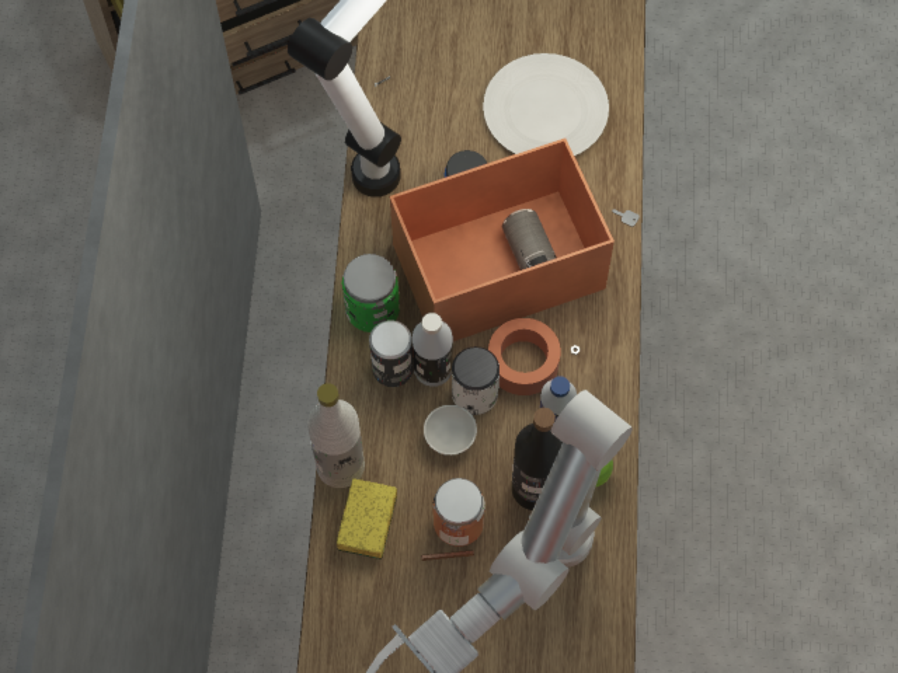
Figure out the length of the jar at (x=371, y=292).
0.4 feet
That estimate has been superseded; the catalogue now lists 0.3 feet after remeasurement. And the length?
0.3 feet
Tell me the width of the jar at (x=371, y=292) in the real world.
0.2 feet
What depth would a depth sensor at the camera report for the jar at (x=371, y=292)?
6.8 feet
